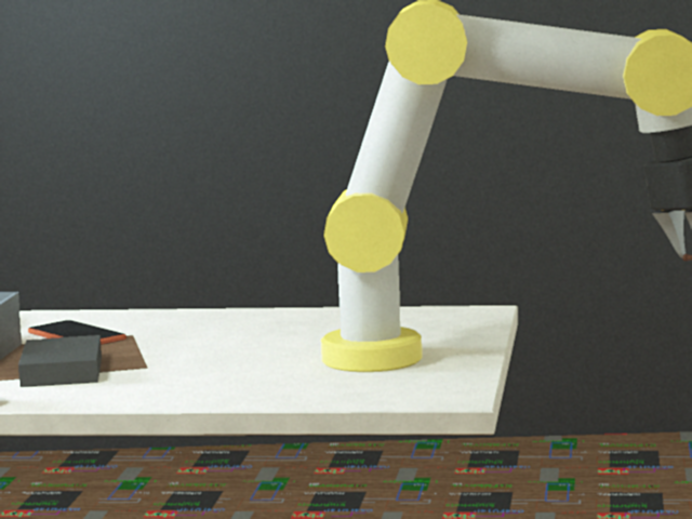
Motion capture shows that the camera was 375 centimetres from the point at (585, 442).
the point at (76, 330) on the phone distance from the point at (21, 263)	179 centimetres.
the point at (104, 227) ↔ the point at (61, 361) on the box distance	197 centimetres.
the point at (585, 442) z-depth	375 centimetres.
